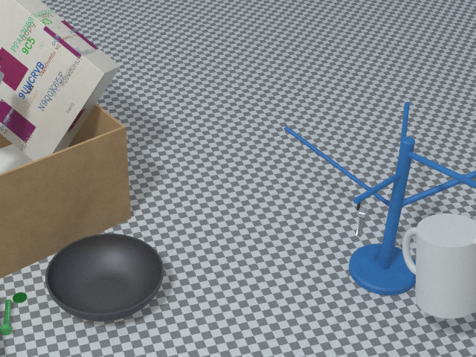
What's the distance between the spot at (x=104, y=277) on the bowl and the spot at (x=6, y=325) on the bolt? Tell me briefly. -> ~0.155m
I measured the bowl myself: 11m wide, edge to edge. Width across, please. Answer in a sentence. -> About 0.158m, going by the photo. Is 11m a typo?
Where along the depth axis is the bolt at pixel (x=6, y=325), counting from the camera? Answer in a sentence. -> It's roughly 1.066m from the lens.
